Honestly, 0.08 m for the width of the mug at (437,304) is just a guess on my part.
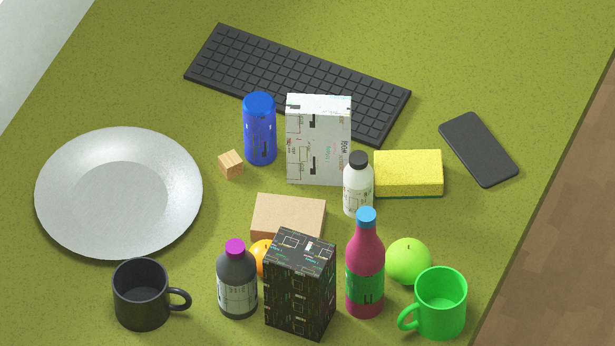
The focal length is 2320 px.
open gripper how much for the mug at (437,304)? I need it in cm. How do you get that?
Depth ≈ 351.1 cm
Edges: (413, 294), (465, 312)
Apparent span = √((465 − 413)² + (312 − 294)²) = 55 px
True span = depth × apparent span ÷ focal length = 351.1 × 55 ÷ 2320 = 8.3 cm
